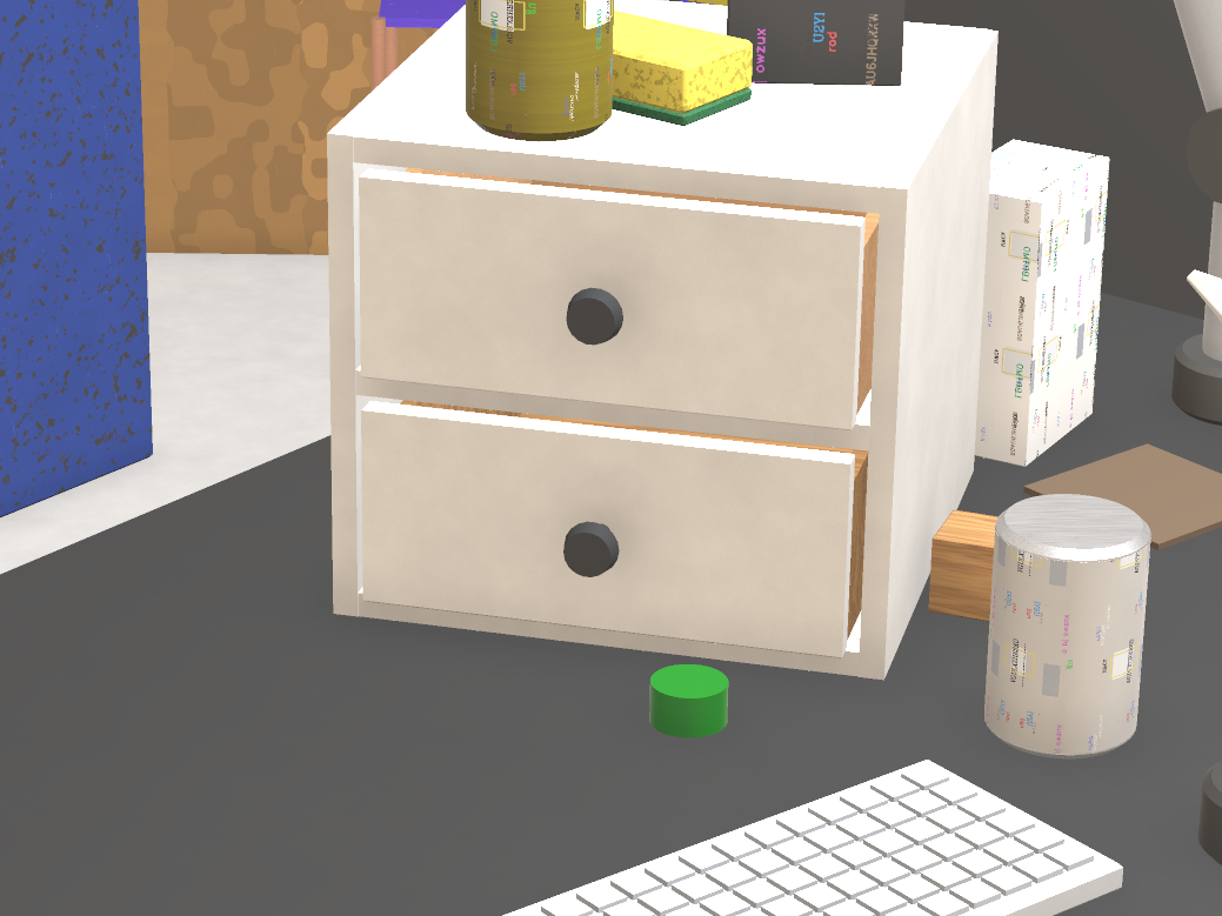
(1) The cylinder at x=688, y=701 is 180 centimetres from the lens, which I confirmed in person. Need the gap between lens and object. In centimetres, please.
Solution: 180 centimetres
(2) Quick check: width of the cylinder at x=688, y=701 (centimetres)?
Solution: 4 centimetres
